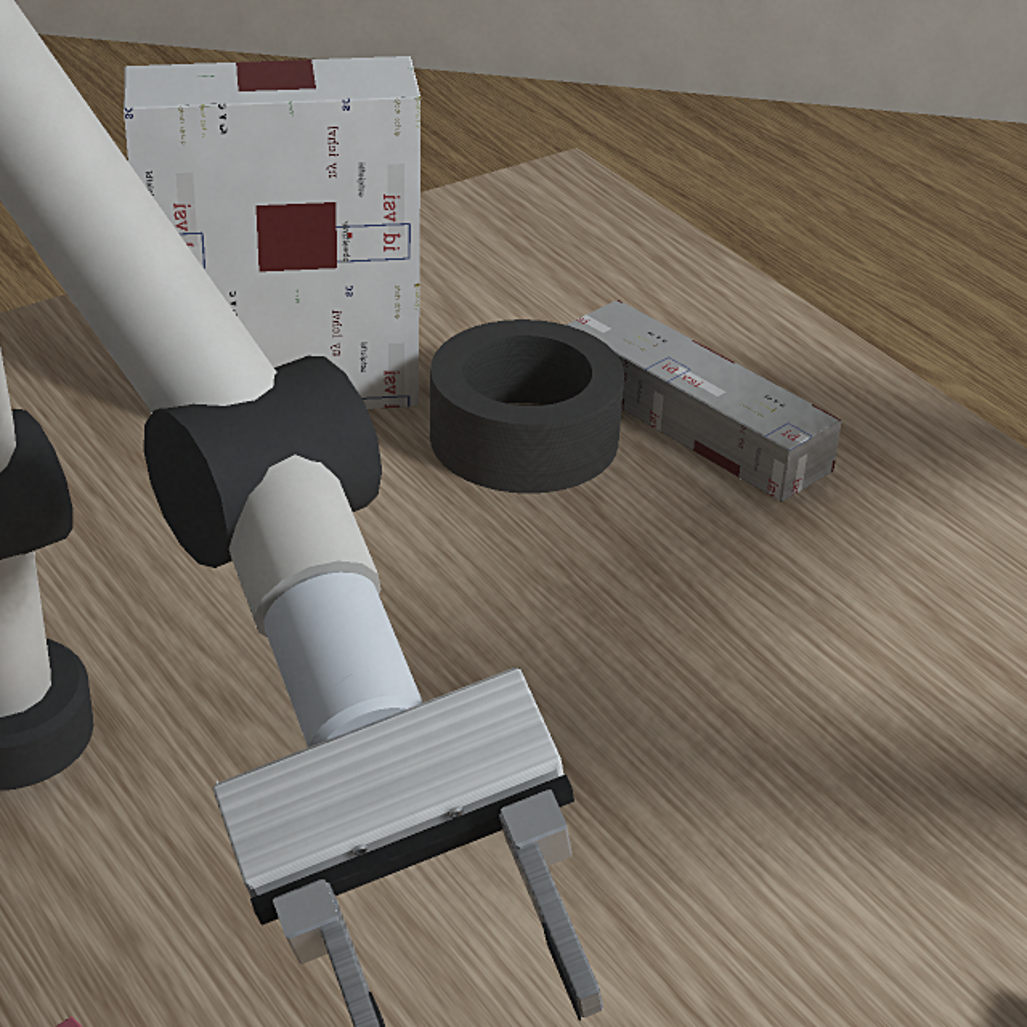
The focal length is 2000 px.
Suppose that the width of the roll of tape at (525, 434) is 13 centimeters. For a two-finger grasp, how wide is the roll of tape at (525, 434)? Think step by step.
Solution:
True size = 13.0 cm (given)
Answer: 13.0 cm
